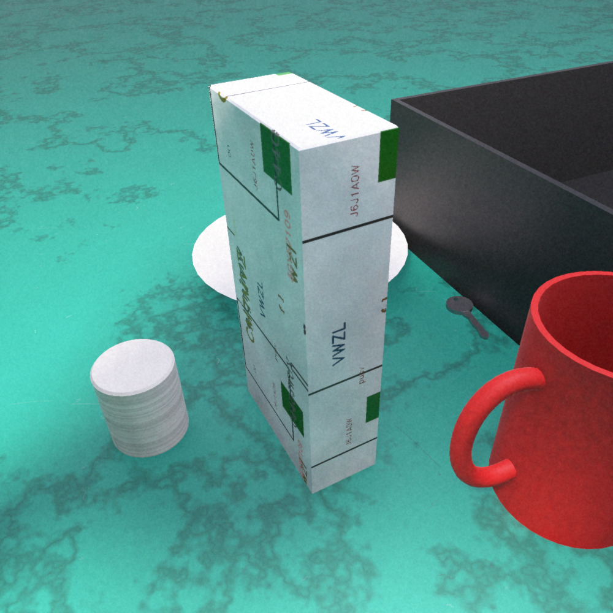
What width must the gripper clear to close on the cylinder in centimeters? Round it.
4 cm
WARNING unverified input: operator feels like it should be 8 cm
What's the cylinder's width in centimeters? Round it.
4 cm
